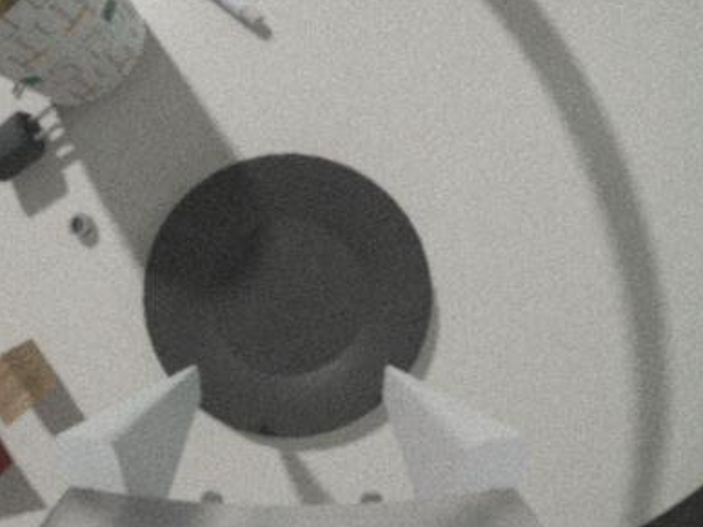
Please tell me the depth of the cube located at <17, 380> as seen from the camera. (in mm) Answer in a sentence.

It's 147 mm away.

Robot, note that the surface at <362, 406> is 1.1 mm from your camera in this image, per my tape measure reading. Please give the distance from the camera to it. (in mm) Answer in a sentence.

It looks closer to 203 mm, so I'd double-check that 1.1 mm.

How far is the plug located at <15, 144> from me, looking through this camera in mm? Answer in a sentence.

I'd estimate 145 mm.

